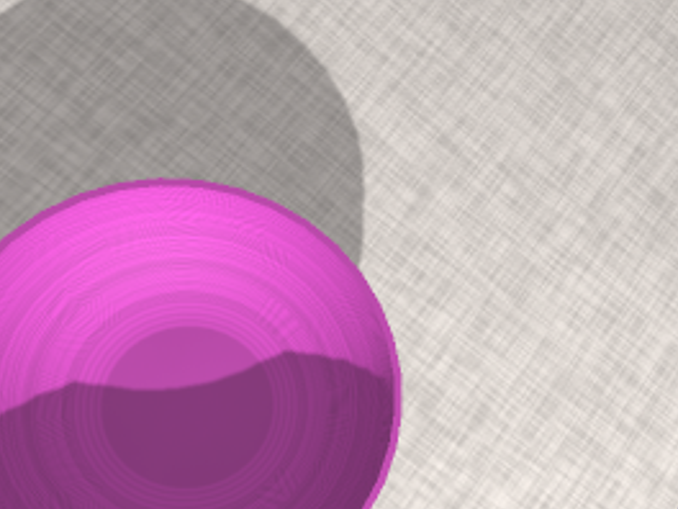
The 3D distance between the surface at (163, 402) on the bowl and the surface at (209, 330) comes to 3.4 centimeters.
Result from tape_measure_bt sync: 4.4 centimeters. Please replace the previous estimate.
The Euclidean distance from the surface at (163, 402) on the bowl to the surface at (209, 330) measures 4.4 centimeters.
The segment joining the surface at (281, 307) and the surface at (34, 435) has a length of 13.4 centimeters.
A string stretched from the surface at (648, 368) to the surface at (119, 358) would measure 29.5 centimeters.
